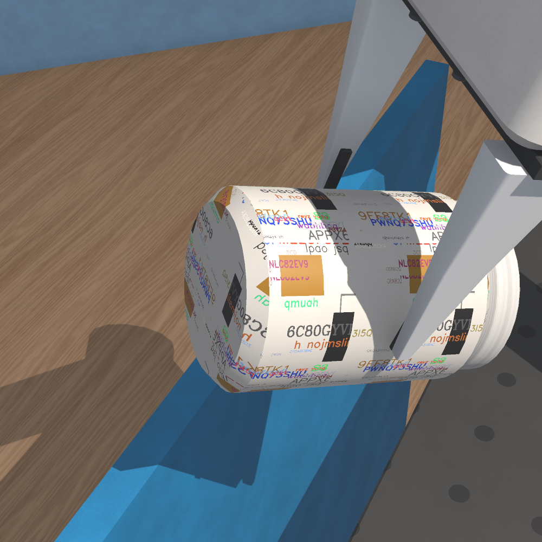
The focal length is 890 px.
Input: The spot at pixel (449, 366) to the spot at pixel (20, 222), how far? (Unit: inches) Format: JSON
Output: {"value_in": 71.2}
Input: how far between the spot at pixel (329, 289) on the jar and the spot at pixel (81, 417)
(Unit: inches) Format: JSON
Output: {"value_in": 53.8}
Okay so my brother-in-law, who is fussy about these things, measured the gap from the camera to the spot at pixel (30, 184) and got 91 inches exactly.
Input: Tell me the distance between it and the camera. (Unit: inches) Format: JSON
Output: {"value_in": 91}
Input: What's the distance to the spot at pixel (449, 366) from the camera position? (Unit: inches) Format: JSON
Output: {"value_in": 15.1}
